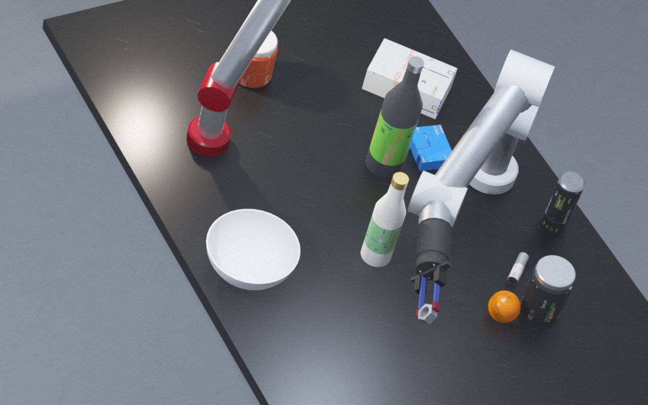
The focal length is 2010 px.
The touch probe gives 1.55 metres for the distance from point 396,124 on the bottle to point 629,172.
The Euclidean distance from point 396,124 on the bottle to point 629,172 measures 1.55 metres.
